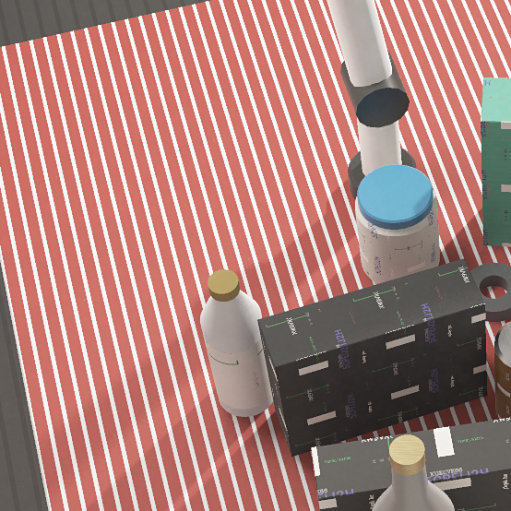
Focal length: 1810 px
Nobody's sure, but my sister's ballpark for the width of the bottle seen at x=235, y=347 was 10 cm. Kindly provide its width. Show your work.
Depth ≈ 181.8 cm
Edges: (207, 349), (260, 337)
Size in pixels = √((260 − 207)² + (349 − 337)²) = 54 px
Actual size = depth × size in pixels / focal length = 181.8 × 54 / 1810 = 5.4 cm
